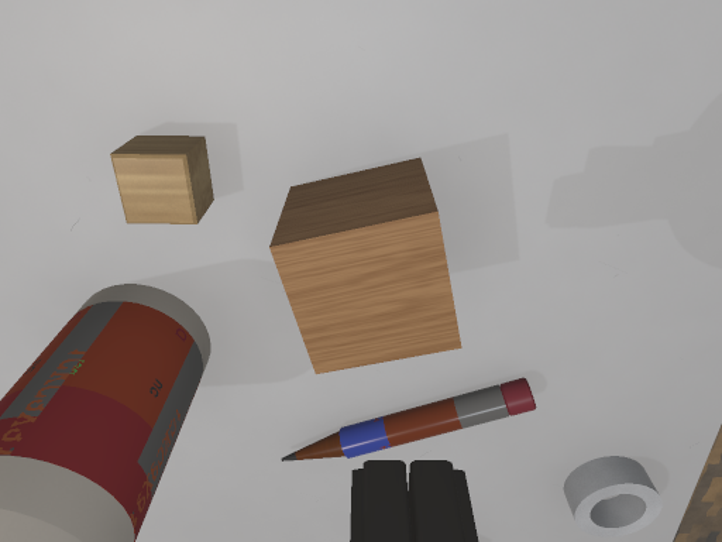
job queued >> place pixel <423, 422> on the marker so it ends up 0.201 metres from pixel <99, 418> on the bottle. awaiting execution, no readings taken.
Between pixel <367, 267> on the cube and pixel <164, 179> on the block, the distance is 0.083 metres.
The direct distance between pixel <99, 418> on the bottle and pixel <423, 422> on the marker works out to 0.157 metres.
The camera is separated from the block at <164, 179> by 0.188 metres.
